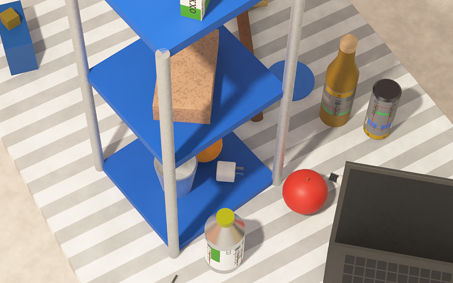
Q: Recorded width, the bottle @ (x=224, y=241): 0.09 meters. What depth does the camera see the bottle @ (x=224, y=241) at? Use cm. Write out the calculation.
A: Actual size = 9.0 cm (as stated)
Edge pixels: (204, 241), (244, 241)
Apparent size = 244 - 204 = 40 px
Focal length ≈ 990 px
Depth = focal length * actual size / apparent size = 990 * 9.0 / 40 = 222.8 cm
